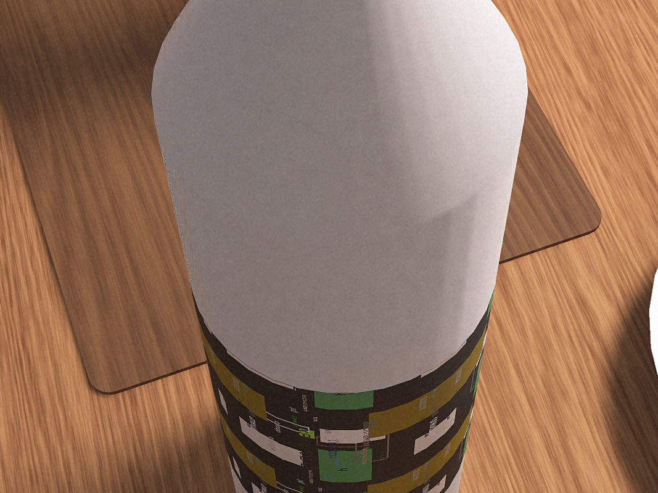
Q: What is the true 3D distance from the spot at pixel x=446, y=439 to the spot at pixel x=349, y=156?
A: approximately 16.1 centimeters
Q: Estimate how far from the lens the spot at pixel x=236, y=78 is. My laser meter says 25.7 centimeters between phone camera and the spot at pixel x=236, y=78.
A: 25.7 centimeters
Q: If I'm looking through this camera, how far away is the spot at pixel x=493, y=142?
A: approximately 27.2 centimeters
